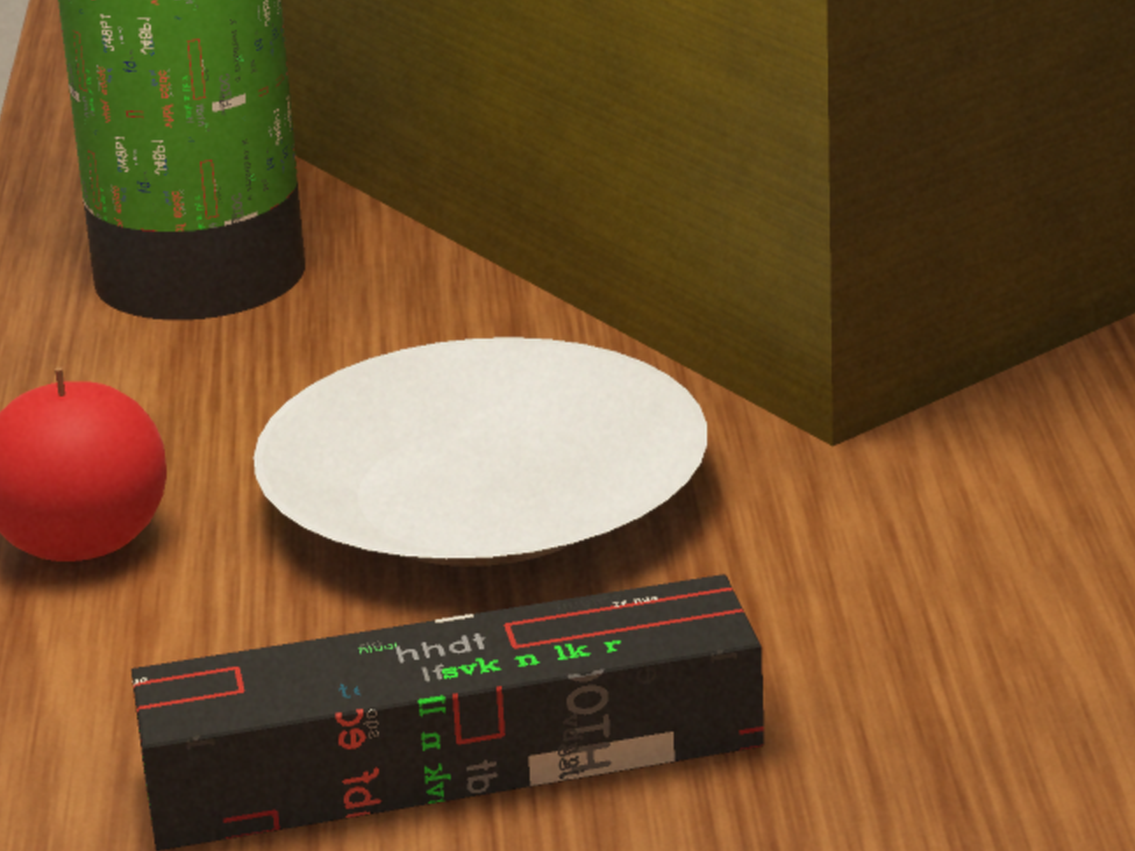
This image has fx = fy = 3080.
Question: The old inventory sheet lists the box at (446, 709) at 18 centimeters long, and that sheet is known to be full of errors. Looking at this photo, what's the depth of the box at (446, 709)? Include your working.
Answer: Actual size ~ 19.0 cm
Edges: (143, 759), (761, 660)
Size in pixels = sqrt((761 - 143)**2 + (759 - 660)**2) = 626 px
Distance = focal length * actual size / size in pixels = 3080 * 19.0 / 626 = 93.5 cm
